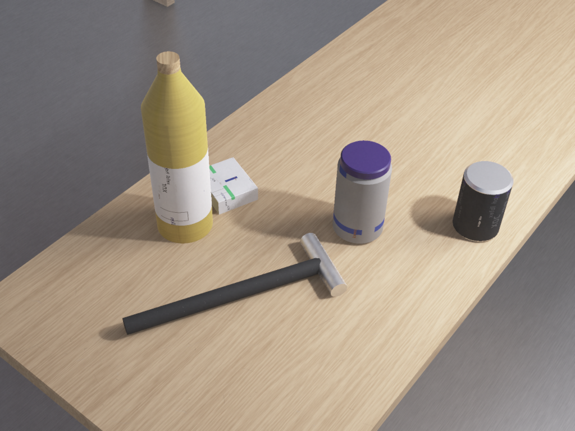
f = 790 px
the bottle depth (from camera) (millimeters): 1100
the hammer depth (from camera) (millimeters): 1139
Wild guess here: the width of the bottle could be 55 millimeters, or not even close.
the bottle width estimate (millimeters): 86
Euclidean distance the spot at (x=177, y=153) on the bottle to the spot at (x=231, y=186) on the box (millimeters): 196
